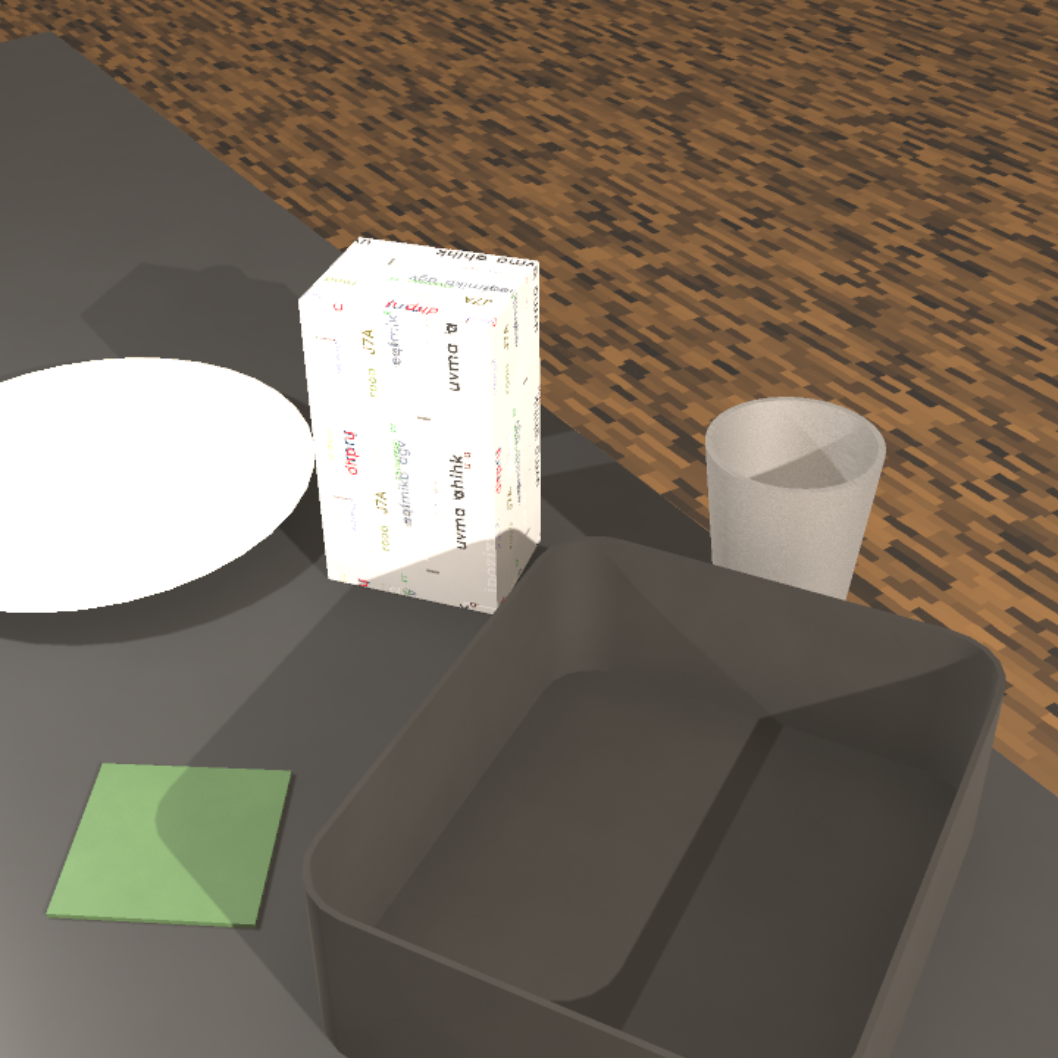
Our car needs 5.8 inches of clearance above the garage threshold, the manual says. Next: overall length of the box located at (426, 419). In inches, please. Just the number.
6.9
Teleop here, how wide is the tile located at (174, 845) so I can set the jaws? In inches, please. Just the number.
3.4
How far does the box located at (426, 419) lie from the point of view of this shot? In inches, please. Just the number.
28.7
